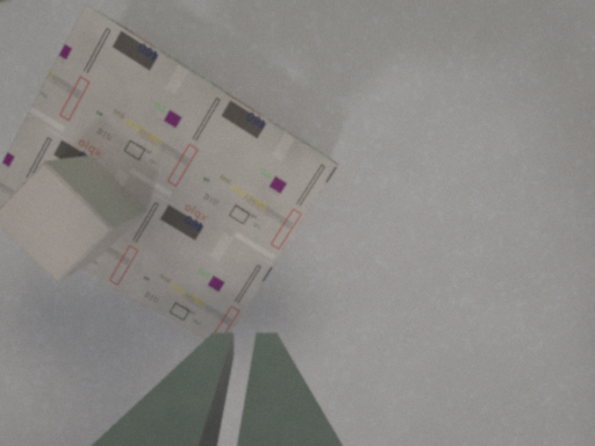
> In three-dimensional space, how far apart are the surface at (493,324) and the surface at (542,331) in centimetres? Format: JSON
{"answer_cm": 3.2}
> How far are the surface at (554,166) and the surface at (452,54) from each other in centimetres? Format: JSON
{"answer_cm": 9.3}
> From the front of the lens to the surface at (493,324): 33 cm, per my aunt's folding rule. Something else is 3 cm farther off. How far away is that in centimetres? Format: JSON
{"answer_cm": 36}
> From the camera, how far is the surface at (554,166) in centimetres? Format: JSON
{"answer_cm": 31.3}
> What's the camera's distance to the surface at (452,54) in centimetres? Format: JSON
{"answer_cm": 30.1}
